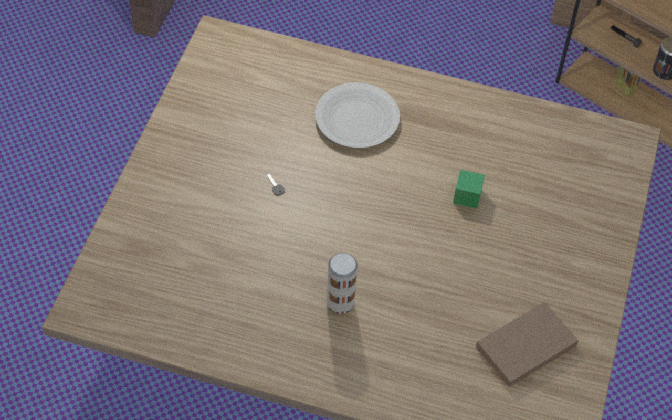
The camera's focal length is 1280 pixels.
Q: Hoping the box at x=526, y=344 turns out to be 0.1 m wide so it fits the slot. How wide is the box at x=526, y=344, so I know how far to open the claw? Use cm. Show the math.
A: Distance ≈ 233.7 cm
Opposite edges: (513, 320), (541, 367)
Apparent size = √((541 - 513)² + (367 - 320)²) = 55 px
Physical size = distance · apparent size / focal length = 233.7 · 55 / 1280 = 10.0 cm
